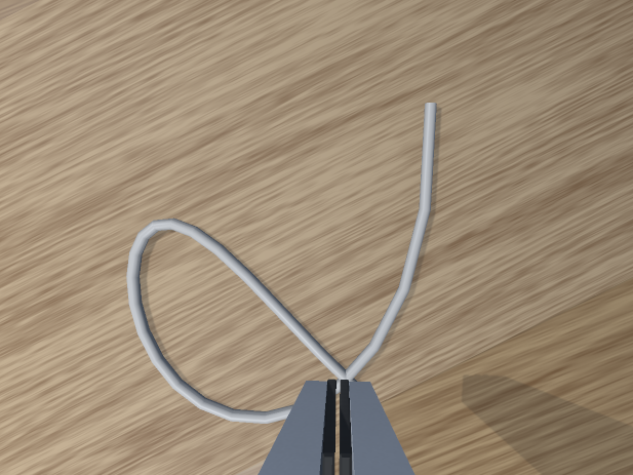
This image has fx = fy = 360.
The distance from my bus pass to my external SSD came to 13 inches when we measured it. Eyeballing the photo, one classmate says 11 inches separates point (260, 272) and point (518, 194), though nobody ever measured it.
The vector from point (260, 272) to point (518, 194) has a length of 5 inches.
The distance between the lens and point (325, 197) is 7 inches.
